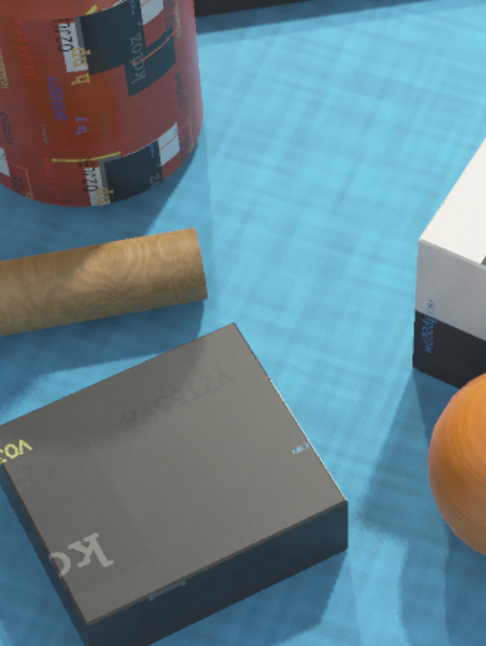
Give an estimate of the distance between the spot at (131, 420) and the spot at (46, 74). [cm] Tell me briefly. approx 11.6 cm
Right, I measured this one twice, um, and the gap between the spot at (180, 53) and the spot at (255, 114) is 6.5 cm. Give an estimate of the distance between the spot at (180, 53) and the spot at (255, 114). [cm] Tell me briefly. Straight line: 6.5 cm.
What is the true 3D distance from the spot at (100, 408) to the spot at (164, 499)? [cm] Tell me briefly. 3.9 cm
